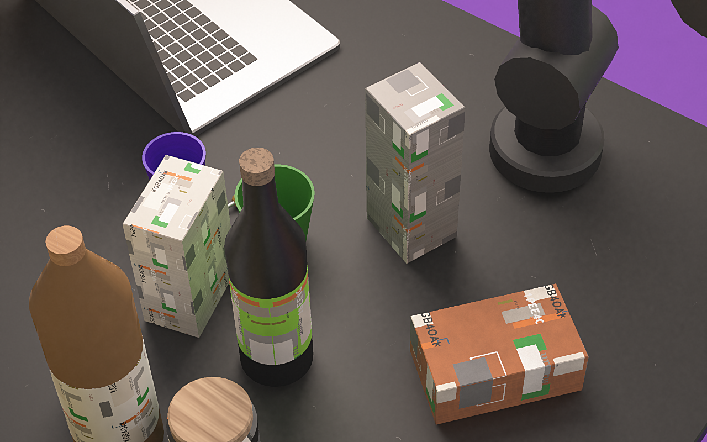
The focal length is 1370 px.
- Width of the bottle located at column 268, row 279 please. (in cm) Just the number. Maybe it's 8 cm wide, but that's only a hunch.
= 7
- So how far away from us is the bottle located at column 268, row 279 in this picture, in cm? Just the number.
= 126
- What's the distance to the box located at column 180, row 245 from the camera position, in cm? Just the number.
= 132
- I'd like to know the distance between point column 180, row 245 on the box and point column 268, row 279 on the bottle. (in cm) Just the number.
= 11
